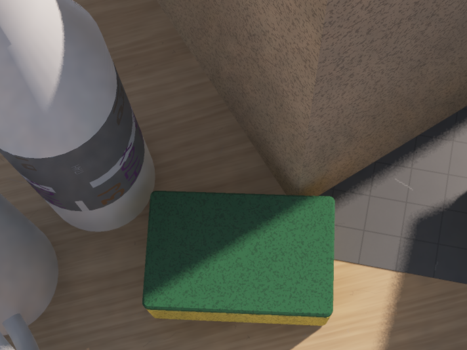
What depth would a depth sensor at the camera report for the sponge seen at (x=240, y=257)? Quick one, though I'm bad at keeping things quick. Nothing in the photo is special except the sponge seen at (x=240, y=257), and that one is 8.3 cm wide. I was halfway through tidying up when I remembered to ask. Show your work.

Real size ≈ 8.3 cm (as stated)
Edges: (237, 321), (241, 193)
Apparent size = √((241 - 237)² + (321 - 193)²) = 128 px
Focal length ≈ 780 px
Distance from the camera = focal length × real size / apparent size = 780 × 8.3 / 128 = 50.6 cm
